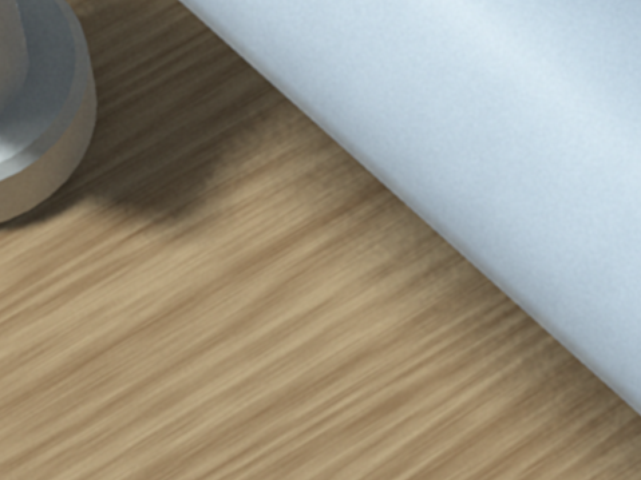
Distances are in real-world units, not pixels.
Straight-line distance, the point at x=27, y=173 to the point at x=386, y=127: 41 cm.
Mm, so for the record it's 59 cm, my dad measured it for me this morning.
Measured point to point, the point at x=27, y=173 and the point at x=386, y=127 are 59 cm apart.
